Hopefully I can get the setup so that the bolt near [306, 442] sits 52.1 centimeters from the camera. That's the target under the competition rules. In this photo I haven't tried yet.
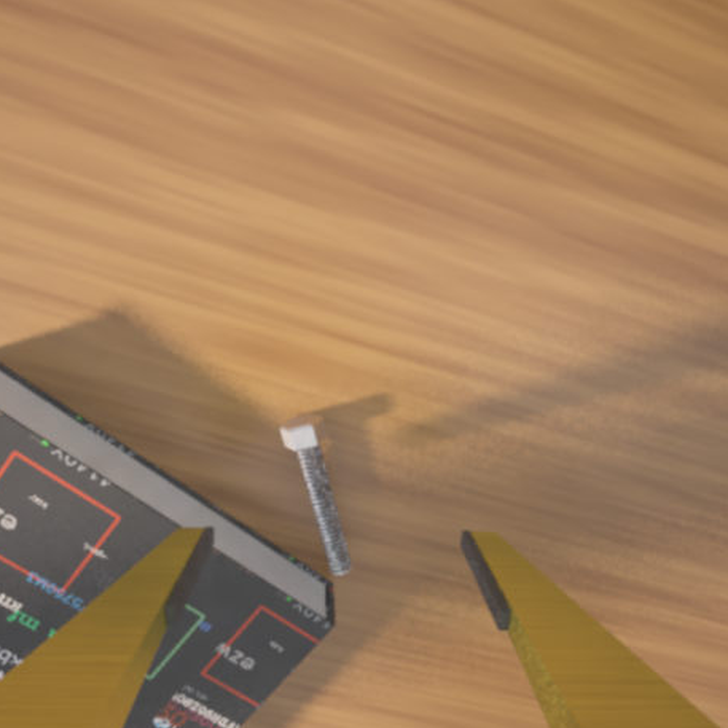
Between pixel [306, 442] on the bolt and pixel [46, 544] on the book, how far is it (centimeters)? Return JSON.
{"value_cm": 8.3}

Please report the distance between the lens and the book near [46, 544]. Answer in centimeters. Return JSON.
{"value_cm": 14.3}

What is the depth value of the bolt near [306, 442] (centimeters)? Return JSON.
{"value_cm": 15.5}

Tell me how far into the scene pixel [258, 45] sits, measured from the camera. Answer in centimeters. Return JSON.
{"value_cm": 14.2}

